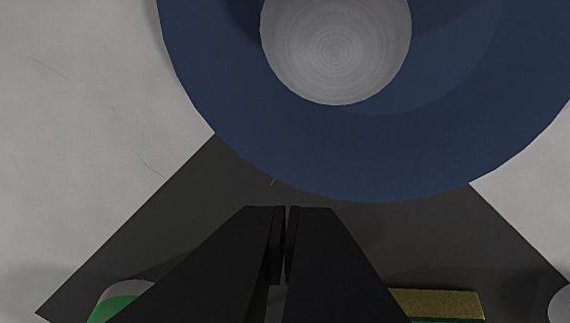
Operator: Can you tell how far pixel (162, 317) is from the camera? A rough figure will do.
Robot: 0.09 m
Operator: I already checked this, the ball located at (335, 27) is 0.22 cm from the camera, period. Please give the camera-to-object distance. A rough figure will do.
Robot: That 0.22 cm doesn't fit this picture. I'd estimate 0.22 m.
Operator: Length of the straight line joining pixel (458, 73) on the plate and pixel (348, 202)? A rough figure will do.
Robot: 0.1 m
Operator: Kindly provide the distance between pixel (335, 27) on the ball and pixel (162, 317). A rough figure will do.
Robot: 0.16 m
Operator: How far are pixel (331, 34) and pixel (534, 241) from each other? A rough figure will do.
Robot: 0.21 m
